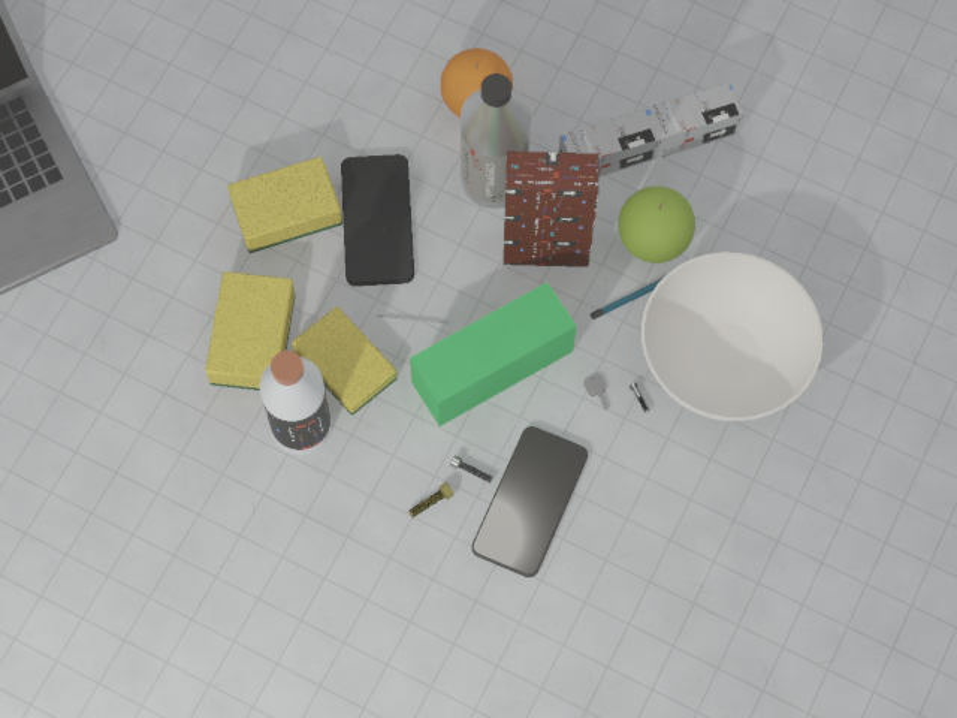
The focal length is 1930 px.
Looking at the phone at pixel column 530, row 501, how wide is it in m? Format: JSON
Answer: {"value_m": 0.07}
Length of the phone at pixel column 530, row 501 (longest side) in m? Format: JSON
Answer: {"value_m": 0.14}
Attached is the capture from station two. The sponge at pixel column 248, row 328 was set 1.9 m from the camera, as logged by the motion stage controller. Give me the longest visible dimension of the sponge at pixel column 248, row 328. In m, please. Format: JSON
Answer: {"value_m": 0.11}
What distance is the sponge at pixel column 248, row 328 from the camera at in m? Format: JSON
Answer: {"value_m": 1.9}
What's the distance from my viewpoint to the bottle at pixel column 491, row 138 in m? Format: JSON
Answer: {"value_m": 1.86}
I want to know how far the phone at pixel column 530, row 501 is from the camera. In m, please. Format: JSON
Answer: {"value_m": 1.87}
